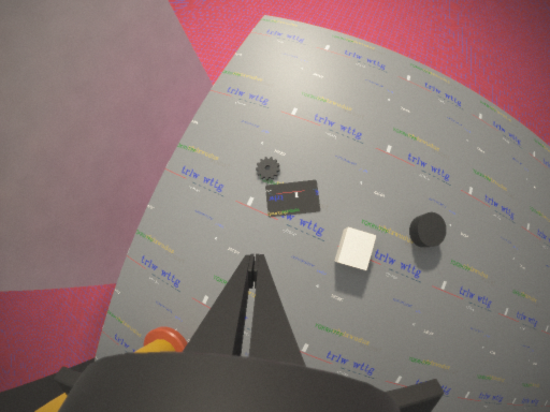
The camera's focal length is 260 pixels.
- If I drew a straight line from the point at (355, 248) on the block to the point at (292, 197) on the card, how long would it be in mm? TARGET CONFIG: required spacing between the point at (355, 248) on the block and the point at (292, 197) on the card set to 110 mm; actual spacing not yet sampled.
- 130 mm.
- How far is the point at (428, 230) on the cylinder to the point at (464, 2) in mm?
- 2381 mm.
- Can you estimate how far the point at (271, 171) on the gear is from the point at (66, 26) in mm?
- 565 mm.
